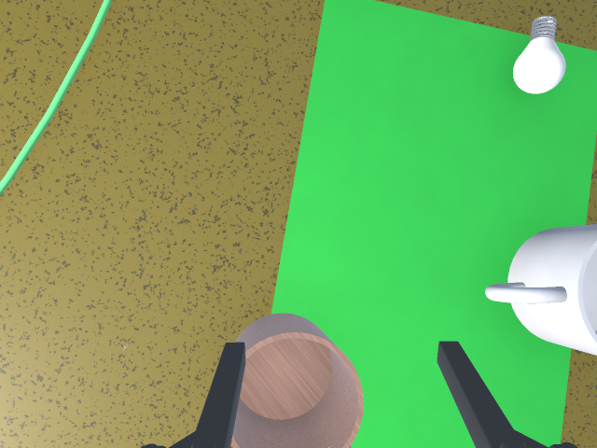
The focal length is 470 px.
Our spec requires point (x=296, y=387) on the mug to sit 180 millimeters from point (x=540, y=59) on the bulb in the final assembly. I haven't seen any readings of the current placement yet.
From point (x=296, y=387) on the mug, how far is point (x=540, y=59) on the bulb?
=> 291 millimeters
